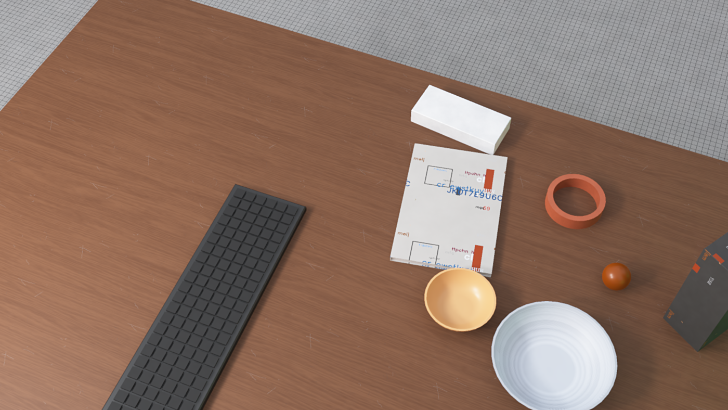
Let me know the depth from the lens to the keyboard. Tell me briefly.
That's 1.3m.
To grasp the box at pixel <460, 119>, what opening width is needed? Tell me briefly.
roughly 0.08m
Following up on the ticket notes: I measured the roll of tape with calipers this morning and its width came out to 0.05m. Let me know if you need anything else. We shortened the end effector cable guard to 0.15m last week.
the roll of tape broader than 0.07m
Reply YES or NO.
NO
